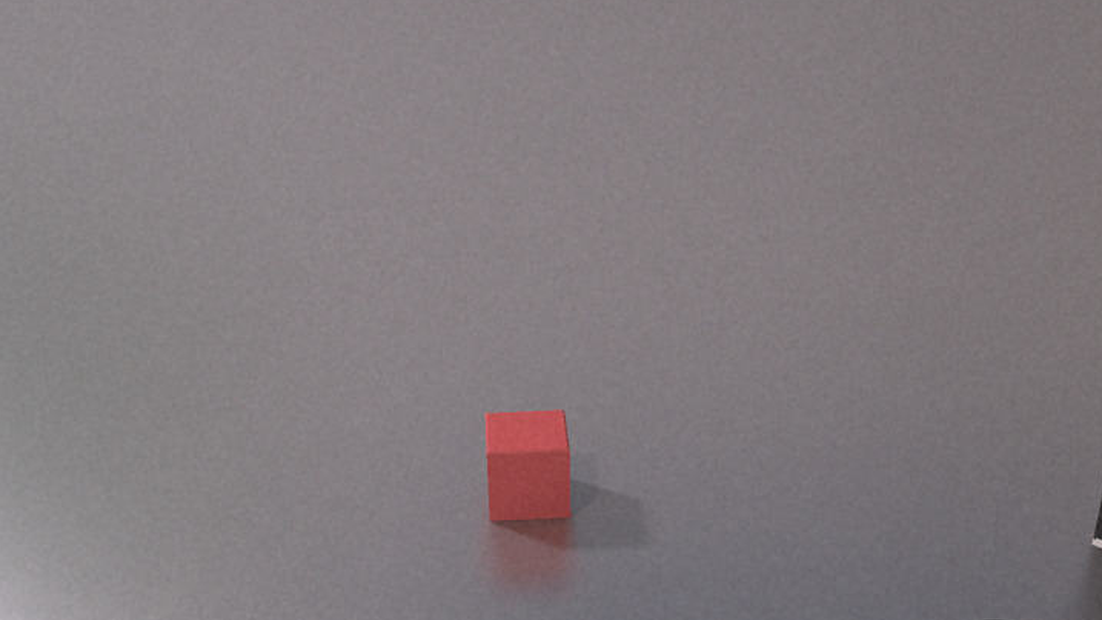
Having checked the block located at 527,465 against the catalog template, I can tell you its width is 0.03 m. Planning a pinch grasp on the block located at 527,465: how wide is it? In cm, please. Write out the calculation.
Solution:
Physical size ≈ 3.0 cm (from the question)
Answer: 3.0 cm
